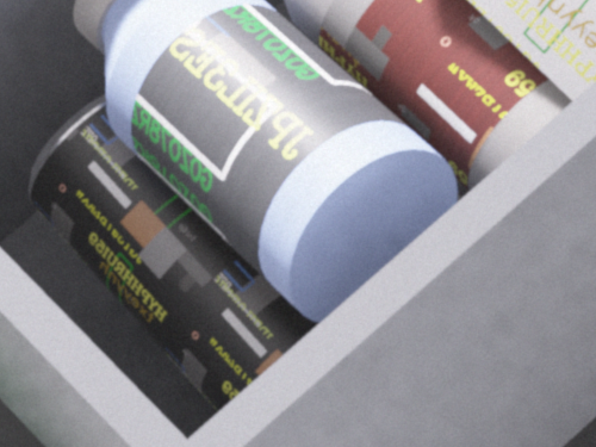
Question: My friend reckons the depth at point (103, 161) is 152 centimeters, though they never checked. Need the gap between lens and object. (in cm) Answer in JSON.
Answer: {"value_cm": 112}

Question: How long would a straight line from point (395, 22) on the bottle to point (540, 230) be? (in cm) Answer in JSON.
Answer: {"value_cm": 9}

